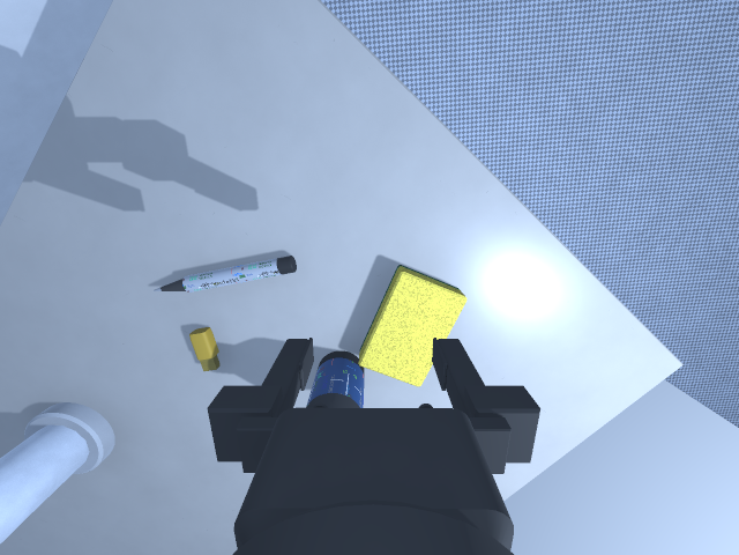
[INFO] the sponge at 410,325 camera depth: 296 millimeters
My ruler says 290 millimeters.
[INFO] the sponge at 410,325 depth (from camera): 290 millimeters
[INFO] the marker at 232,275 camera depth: 289 millimeters
